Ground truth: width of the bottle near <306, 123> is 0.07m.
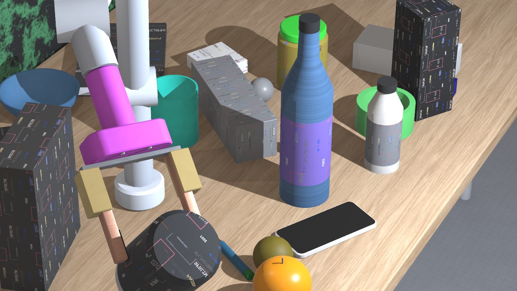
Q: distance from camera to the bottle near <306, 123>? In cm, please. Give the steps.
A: Actual size = 7.0 cm (as stated)
Opposite edges: (280, 109), (332, 111)
Size in pixels = √((332 - 280)² + (111 - 109)²) = 52 px
Focal length ≈ 1370 px
Depth = focal length × actual size / size in pixels = 1370 × 7.0 / 52 = 184.4 cm
